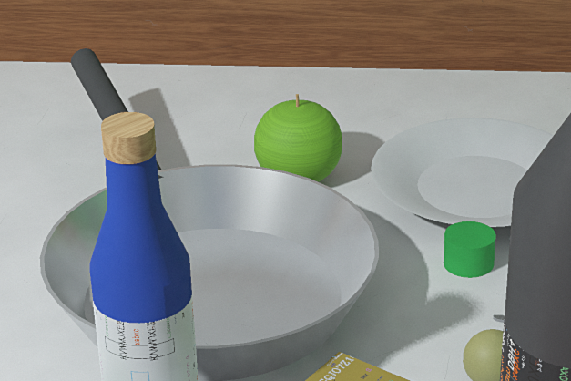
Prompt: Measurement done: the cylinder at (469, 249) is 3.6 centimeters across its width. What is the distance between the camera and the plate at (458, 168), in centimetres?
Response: around 131.2 centimeters

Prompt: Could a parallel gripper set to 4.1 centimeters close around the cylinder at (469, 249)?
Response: yes

